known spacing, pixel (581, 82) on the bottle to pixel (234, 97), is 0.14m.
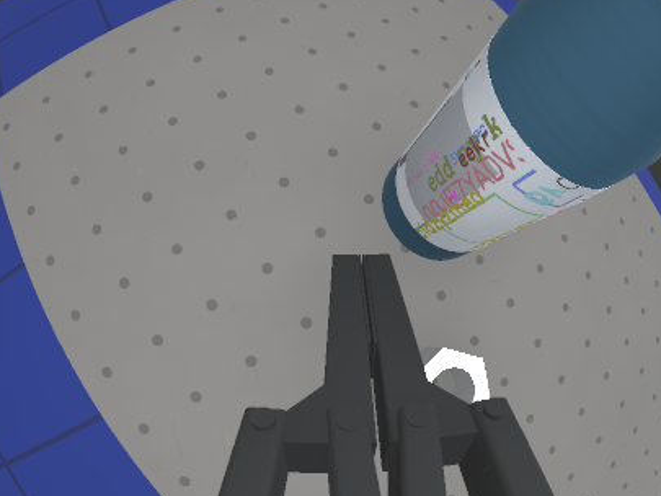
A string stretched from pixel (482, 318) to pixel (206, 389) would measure 0.114m.
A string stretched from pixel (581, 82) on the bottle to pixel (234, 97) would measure 0.14m.
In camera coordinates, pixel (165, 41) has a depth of 0.156m.
